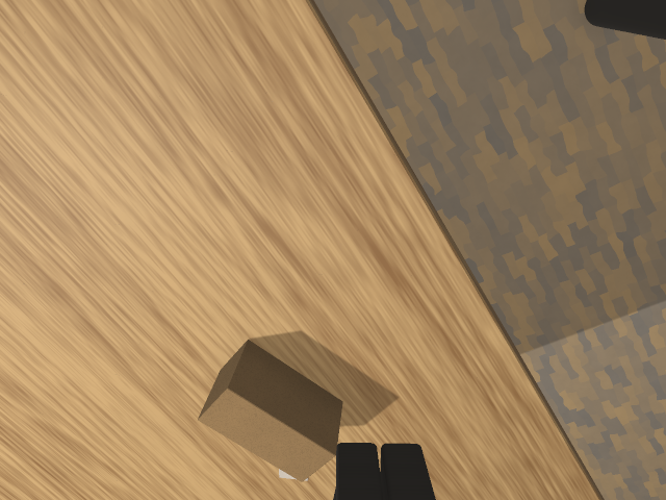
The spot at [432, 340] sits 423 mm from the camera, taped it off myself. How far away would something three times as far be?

1269 mm.

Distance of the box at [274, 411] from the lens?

Approximately 405 mm.

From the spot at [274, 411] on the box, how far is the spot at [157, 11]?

Approximately 312 mm.

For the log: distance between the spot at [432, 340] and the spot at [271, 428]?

Approximately 157 mm.

